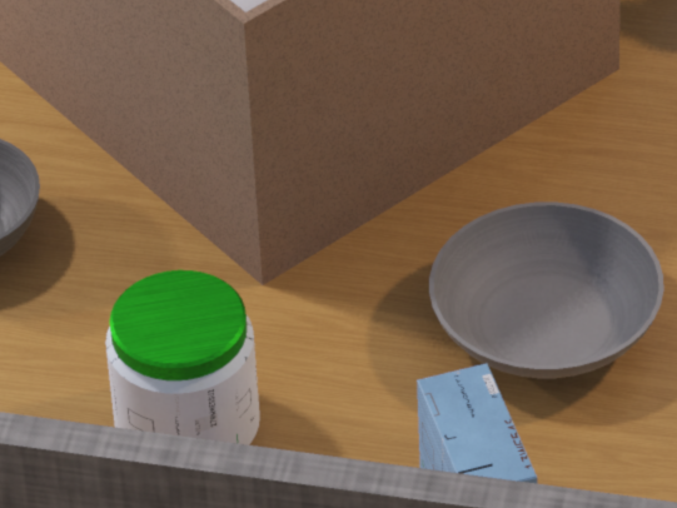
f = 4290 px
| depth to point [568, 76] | 2.77 meters. |
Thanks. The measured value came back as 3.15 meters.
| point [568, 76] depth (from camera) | 3.15 meters. |
